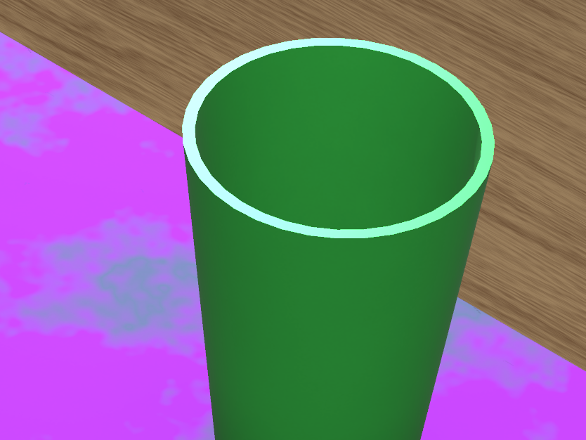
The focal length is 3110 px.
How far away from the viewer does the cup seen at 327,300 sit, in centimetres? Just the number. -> 72.6
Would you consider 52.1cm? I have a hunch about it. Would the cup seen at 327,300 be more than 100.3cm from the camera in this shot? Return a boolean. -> false
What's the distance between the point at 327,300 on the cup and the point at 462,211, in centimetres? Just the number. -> 3.8
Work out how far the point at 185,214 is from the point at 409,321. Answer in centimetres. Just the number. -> 14.8
